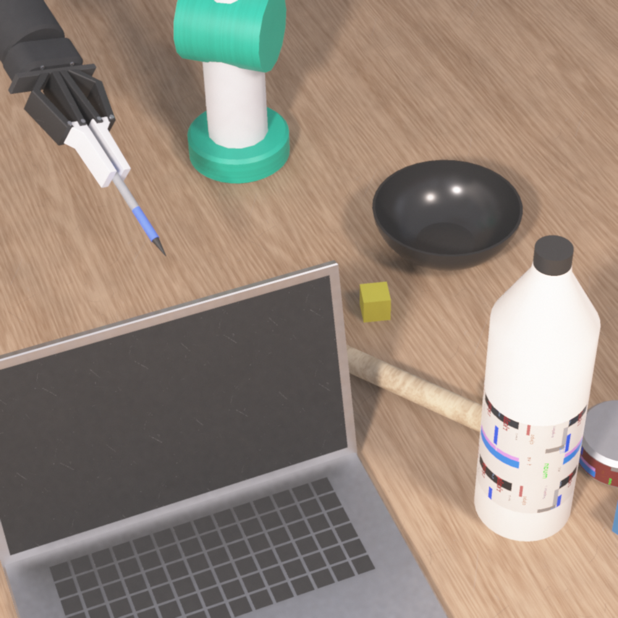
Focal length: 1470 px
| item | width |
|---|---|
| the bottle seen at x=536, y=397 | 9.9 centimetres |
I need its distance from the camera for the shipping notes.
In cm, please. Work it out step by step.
Physical size = 9.9 cm (from the question)
Endpoints: (484, 379), (589, 396)
Size in the image = √((589 - 484)² + (396 - 379)²) = 106 px
Distance = focal length · physical size / size in the image = 1470 · 9.9 / 106 = 137.3 cm
